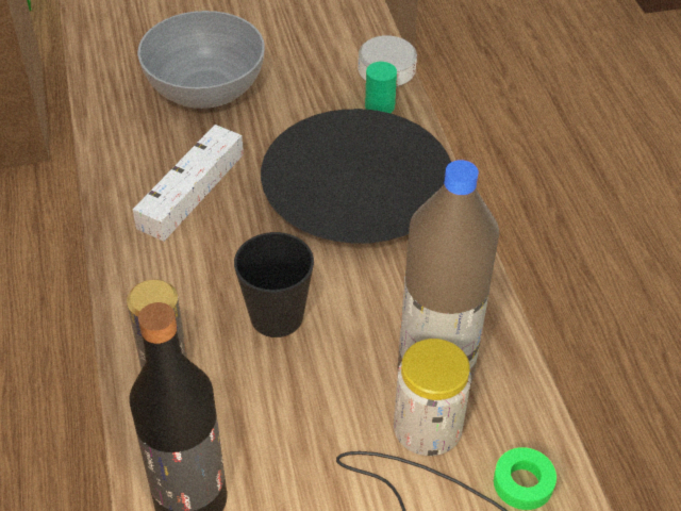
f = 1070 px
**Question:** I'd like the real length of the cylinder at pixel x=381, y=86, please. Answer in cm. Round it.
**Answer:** 7

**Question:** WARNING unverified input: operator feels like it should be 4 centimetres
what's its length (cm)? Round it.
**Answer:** 7

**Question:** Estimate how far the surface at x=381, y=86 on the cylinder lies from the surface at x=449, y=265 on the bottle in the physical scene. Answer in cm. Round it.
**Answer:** 51

